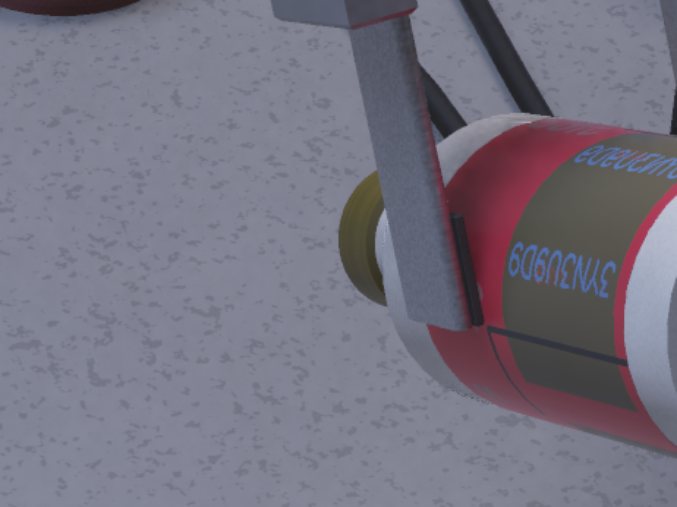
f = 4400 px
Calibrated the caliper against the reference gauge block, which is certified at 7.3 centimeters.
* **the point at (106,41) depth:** 111.8 centimeters.
